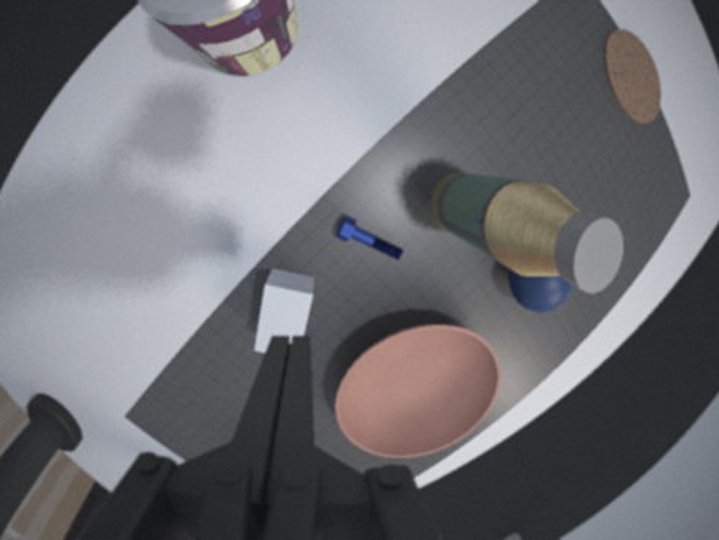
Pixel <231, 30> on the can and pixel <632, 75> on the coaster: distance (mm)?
370 millimeters

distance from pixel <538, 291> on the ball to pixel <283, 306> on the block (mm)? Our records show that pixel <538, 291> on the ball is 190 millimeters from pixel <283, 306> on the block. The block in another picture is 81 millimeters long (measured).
190 millimeters

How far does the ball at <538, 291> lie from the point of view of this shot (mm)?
231 millimeters

